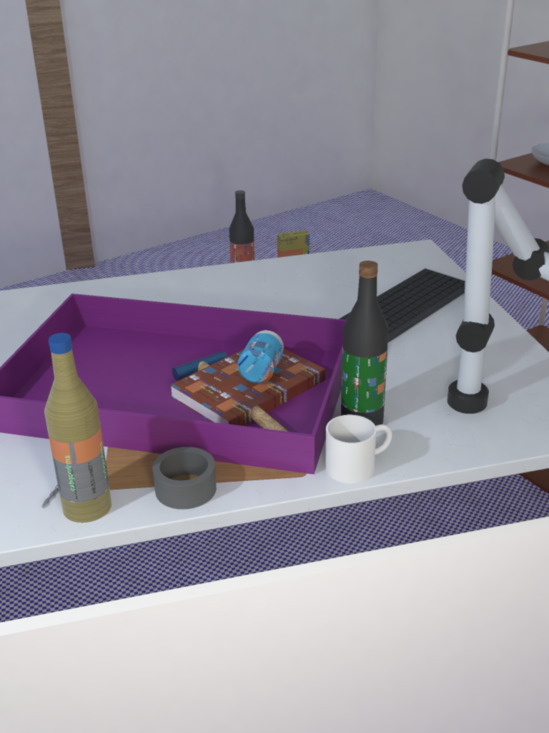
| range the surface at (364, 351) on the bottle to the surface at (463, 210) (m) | 2.94 |
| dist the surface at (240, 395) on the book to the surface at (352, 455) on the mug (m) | 0.29 |
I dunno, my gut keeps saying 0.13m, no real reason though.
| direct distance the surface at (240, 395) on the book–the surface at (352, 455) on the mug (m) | 0.29 |
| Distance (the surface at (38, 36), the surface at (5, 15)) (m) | 0.14 |
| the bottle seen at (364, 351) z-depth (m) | 1.44 |
